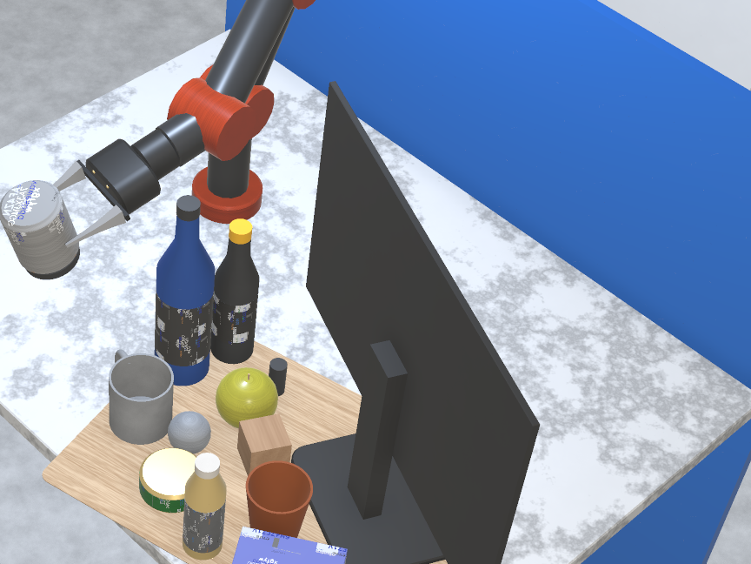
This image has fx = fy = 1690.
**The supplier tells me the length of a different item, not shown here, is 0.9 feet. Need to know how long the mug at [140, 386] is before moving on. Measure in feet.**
~0.4 feet.

